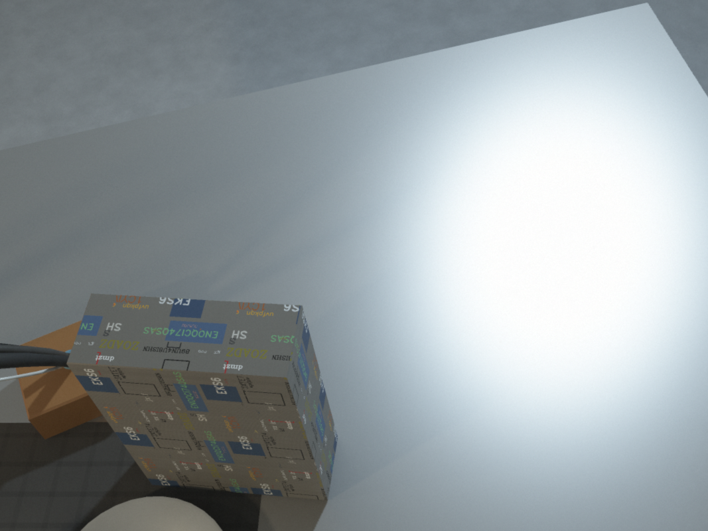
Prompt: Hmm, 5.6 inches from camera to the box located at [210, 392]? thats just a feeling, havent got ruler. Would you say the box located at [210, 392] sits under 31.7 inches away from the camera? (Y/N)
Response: Y

